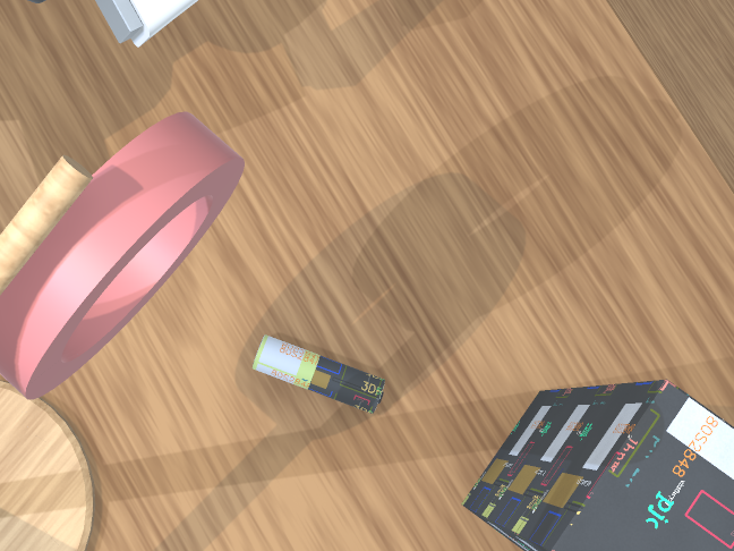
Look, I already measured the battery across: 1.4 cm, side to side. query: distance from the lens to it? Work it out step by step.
Real size ≈ 1.4 cm (given)
Endpoints: (313, 390), (326, 357)
Apparent size = √((326 − 313)² + (390 − 357)²) = 35 px
Focal length ≈ 1280 px
Distance from the camera = focal length × real size ÷ apparent size = 1280 × 1.4 ÷ 35 = 51.2 cm
